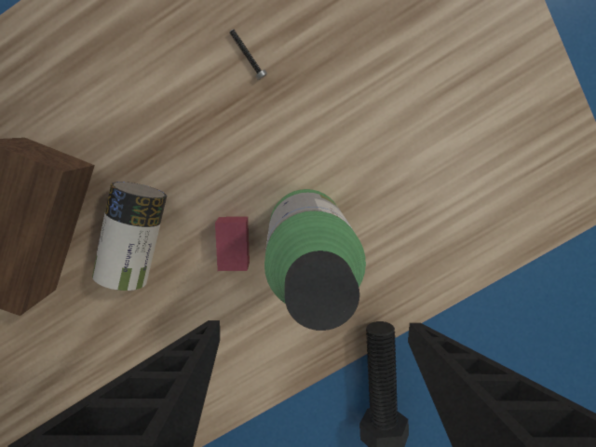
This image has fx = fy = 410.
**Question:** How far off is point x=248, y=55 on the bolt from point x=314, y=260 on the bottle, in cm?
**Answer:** 15cm

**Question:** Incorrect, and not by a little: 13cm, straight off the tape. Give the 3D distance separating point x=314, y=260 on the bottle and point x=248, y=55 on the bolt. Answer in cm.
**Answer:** 13cm

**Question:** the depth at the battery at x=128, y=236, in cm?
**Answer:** 21.3cm

